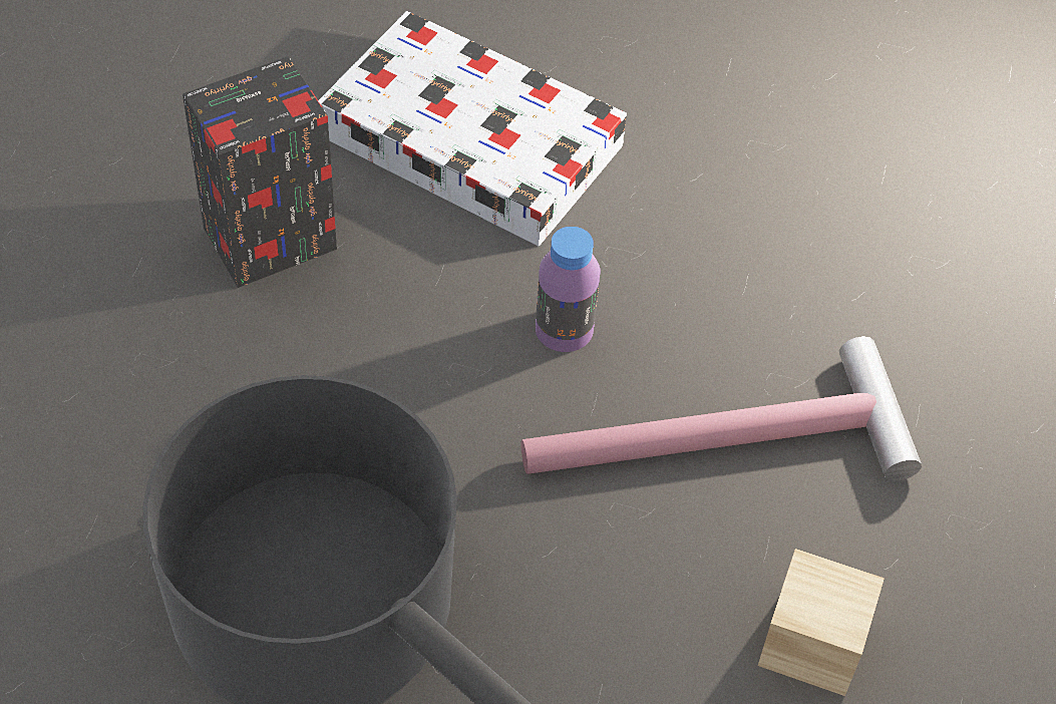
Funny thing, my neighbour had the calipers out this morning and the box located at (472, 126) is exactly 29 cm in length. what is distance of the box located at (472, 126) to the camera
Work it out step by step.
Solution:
True size = 29.0 cm (from the question)
Opposite edges: (354, 65), (589, 183)
Apparent size = √((589 - 354)² + (183 - 65)²) = 263 px
Focal length ≈ 1830 px
Depth = focal length × true size / apparent size = 1830 × 29.0 / 263 = 201.8 cm
